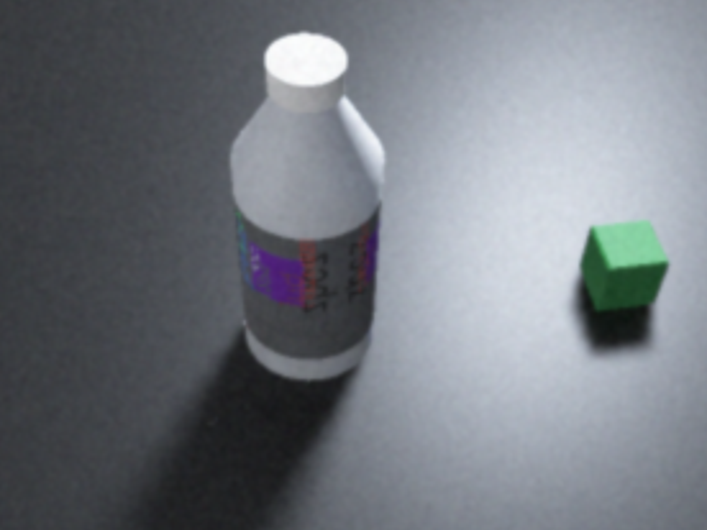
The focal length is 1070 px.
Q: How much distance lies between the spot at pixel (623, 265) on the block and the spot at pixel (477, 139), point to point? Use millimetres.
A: 144 mm.
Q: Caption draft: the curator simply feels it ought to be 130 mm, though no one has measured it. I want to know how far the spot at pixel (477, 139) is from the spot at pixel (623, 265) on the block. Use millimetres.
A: 144 mm.
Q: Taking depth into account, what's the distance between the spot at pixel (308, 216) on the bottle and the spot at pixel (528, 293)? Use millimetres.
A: 164 mm.
